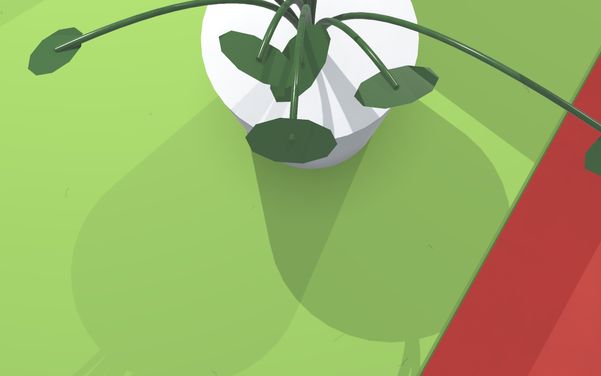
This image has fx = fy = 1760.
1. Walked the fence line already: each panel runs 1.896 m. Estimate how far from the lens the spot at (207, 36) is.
1.111 m
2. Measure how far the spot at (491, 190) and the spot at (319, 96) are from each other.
0.172 m
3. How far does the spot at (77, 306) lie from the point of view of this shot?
1.189 m
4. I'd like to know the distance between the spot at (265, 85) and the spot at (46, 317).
0.229 m
